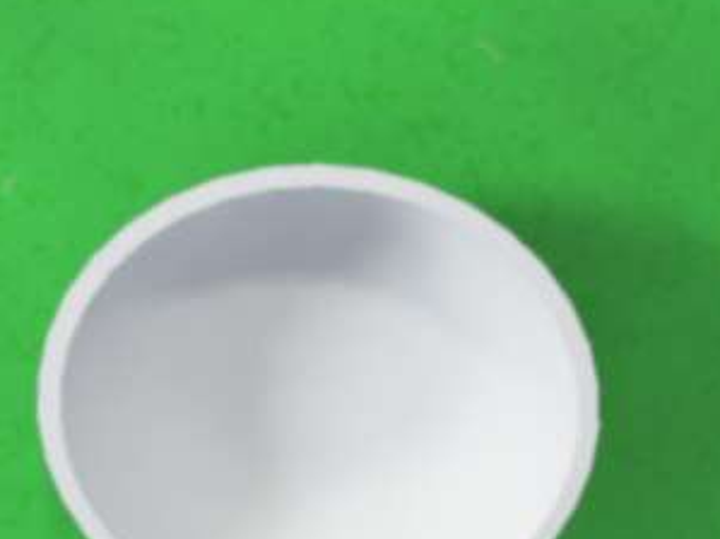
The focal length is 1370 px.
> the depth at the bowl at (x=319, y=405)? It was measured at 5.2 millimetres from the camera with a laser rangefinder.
About 224 millimetres, going by the photo. Is 5.2 millimetres a typo?
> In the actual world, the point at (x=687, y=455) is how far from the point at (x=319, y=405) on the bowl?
63 millimetres
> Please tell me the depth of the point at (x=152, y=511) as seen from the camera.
222 millimetres
